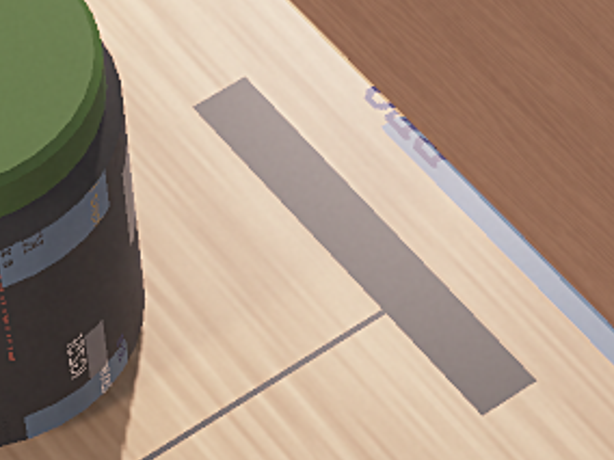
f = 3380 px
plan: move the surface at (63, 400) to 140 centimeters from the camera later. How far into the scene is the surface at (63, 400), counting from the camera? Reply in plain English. 85 centimeters from the camera.
